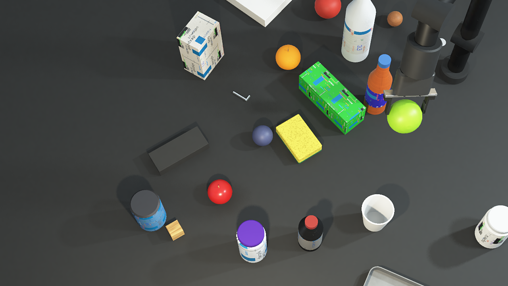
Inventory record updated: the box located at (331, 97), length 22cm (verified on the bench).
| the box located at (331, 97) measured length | 22cm |
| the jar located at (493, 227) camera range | 187cm |
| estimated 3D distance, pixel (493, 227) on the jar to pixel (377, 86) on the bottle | 49cm |
